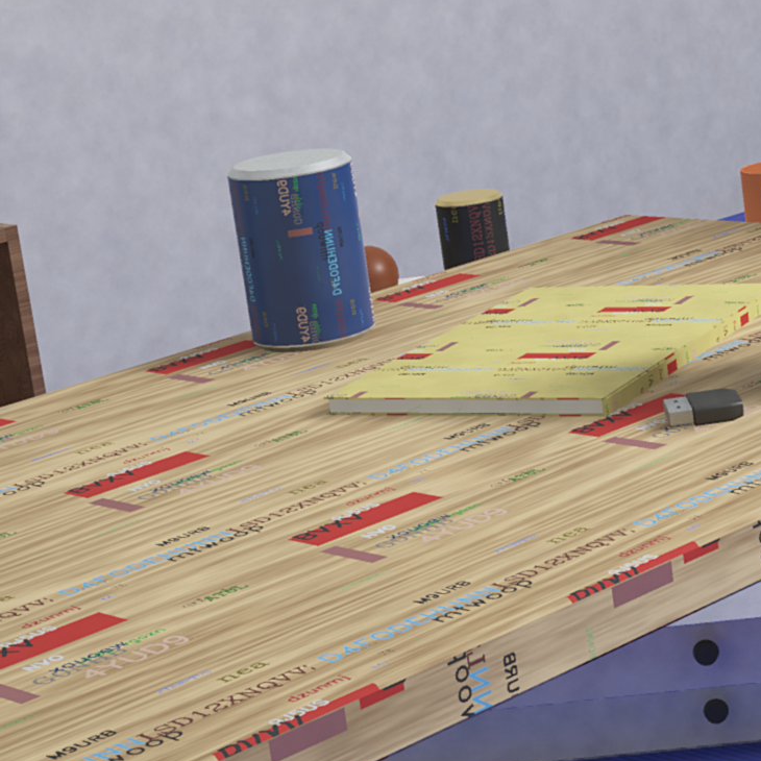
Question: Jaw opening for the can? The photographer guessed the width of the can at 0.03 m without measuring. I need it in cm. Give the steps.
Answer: Distance ≈ 155.2 cm
Edges: (240, 259), (363, 241)
Apparent span = √((363 - 240)² + (259 - 241)²) = 124 px
Focal length ≈ 2620 px
True span = distance · apparent span / focal length = 155.2 · 124 / 2620 = 7.3 cm
